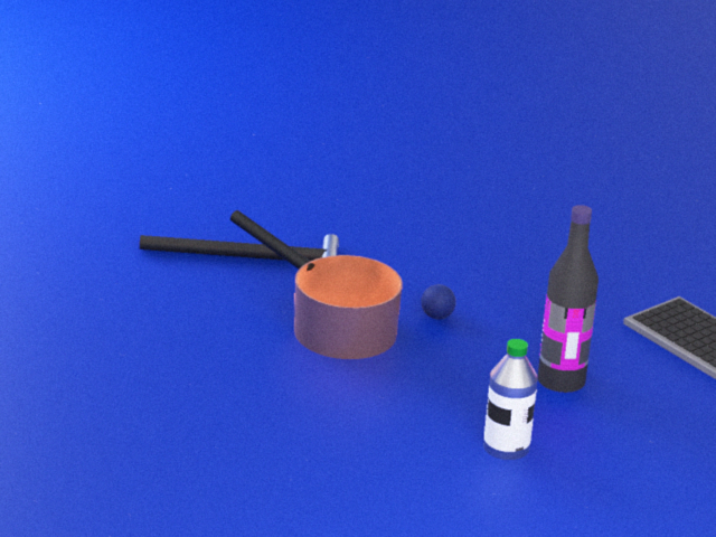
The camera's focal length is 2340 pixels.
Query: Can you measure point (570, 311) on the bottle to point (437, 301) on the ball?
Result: Around 0.29 m
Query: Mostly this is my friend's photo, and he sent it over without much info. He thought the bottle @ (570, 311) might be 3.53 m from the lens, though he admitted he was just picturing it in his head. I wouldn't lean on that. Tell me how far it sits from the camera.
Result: Around 3.56 m
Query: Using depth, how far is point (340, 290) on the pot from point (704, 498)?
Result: Around 0.73 m
